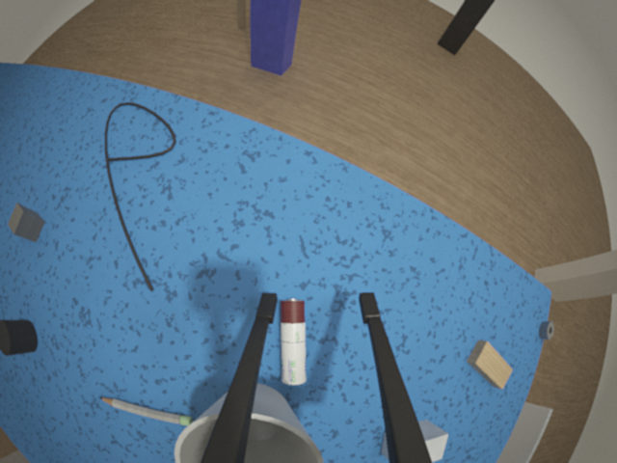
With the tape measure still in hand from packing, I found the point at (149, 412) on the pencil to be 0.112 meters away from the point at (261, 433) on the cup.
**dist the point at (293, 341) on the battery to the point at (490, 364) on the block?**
I get 0.243 meters.

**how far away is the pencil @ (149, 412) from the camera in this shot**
0.159 meters.

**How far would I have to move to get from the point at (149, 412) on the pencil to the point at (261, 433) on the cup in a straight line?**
I get 0.112 meters.

